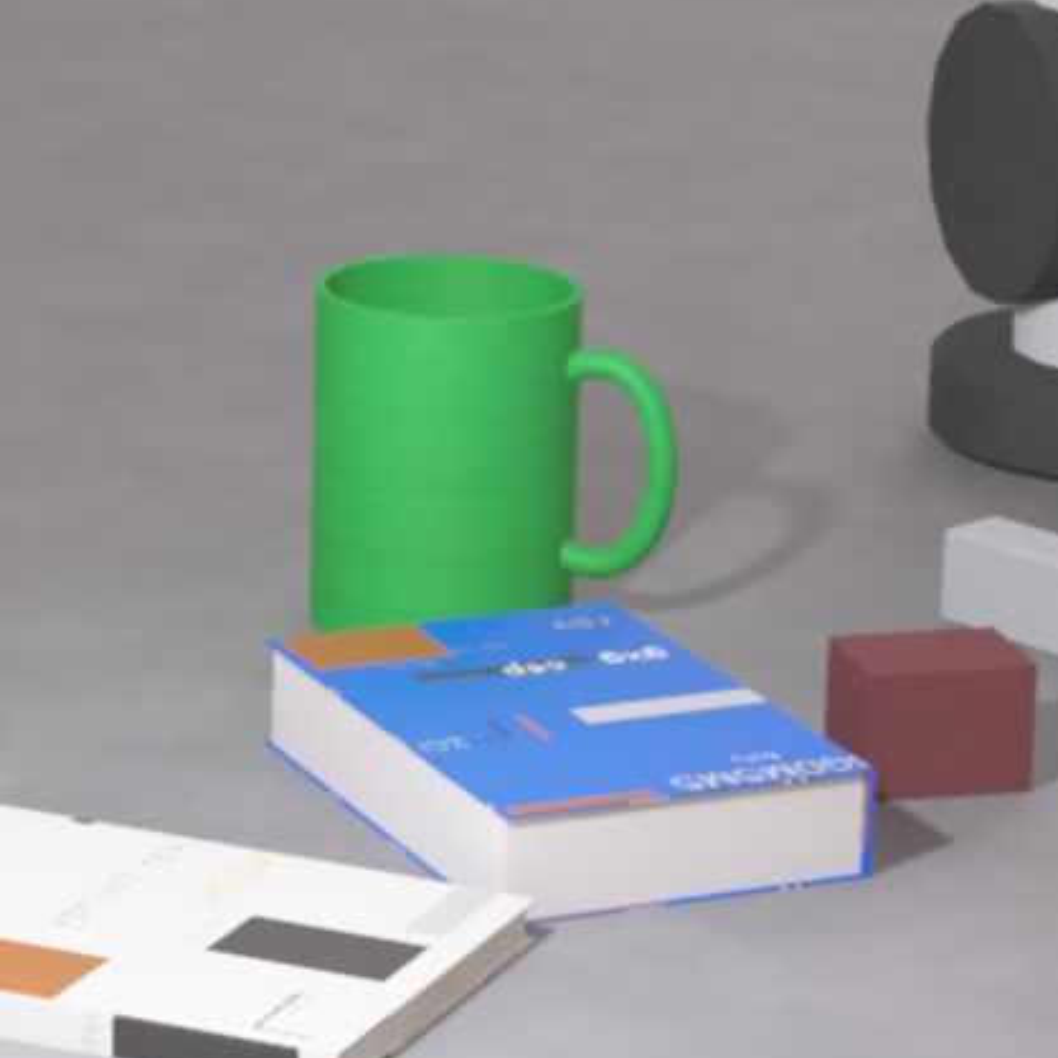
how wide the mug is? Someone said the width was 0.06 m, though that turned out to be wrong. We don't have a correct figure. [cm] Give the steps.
Depth ≈ 179.6 cm
Edges: (313, 444), (676, 444)
Apparent span = 676 - 313 = 363 px
Focal length ≈ 5610 px
Physical span = depth * apparent span / focal length = 179.6 * 363 / 5610 = 11.6 cm
